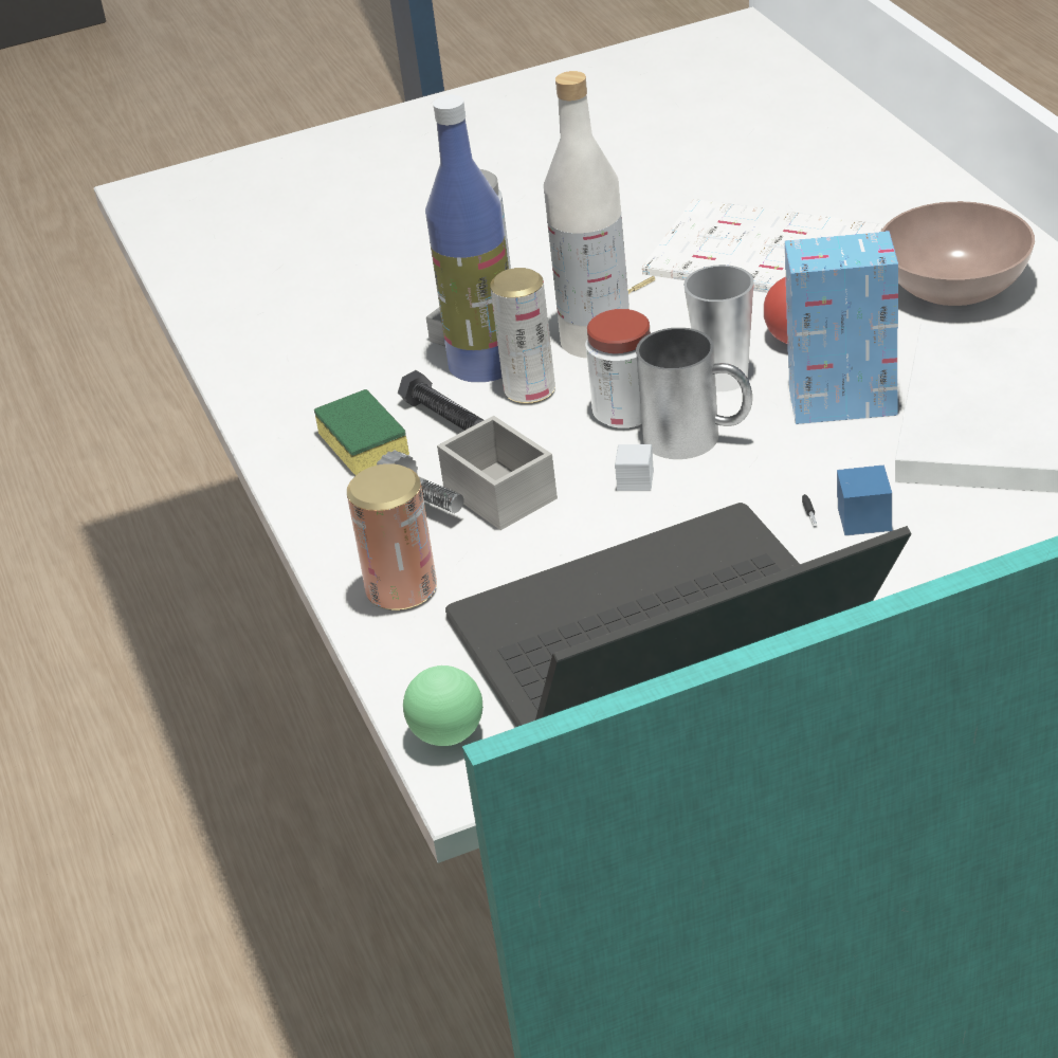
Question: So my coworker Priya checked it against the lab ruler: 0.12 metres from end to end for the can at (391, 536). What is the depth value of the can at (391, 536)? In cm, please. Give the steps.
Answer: Actual size ≈ 12.0 cm (as stated)
Edge pixels: (379, 464), (405, 608)
Size in pixels = √((405 − 379)² + (608 − 464)²) = 146 px
Focal length ≈ 2100 px
Depth = focal length × actual size / size in pixels = 2100 × 12.0 / 146 = 172.6 cm
